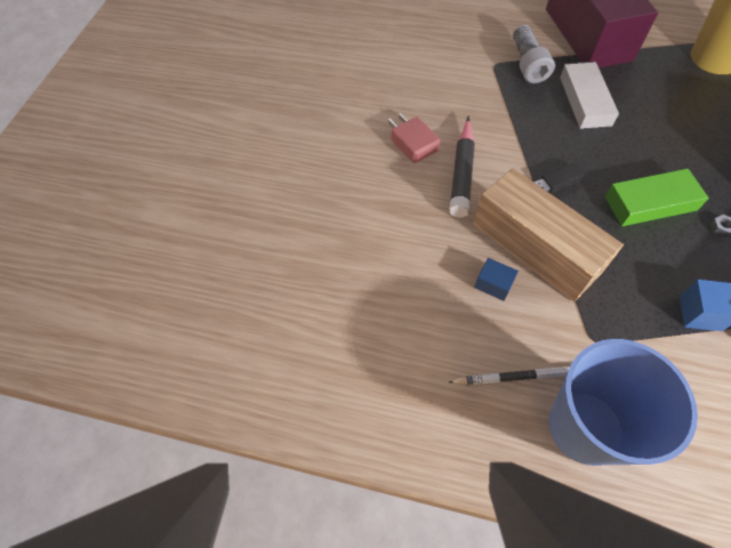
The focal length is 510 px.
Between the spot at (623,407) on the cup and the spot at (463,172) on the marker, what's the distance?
230 mm
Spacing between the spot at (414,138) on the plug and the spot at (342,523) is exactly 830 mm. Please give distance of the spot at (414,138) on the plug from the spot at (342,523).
830 mm
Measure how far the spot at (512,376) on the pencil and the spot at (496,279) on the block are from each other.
75 mm
